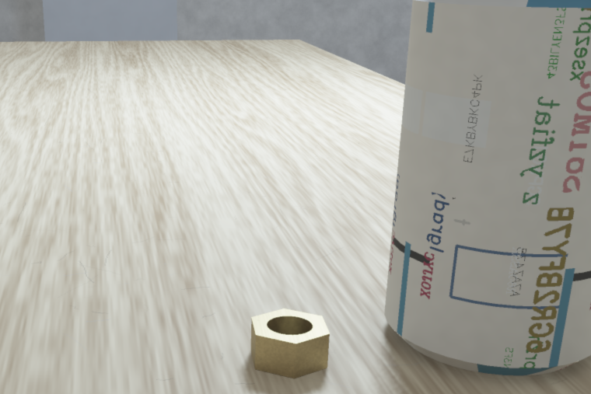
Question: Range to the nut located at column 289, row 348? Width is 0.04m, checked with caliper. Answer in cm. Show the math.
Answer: Real size ≈ 4.0 cm (as stated)
Opposite edges: (251, 342), (328, 344)
Size in pixels = √((328 − 251)² + (344 − 342)²) = 77 px
Focal length ≈ 830 px
Distance from the camera = focal length × real size / size in pixels = 830 × 4.0 / 77 = 43.1 cm
